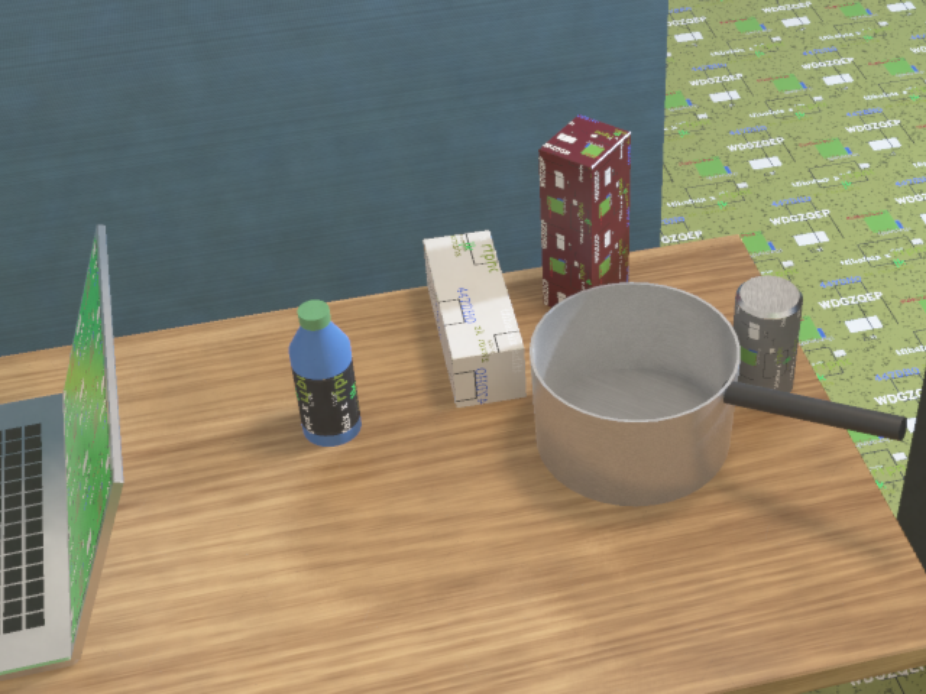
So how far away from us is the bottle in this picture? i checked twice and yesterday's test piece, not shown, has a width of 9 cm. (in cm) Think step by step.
True span ≈ 5.5 cm
Opposite edges: (294, 378), (351, 368)
Apparent span = √((351 - 294)² + (378 - 368)²) = 58 px
Focal length ≈ 1520 px
Depth = focal length · true span / apparent span = 1520 · 5.5 / 58 = 144.1 cm
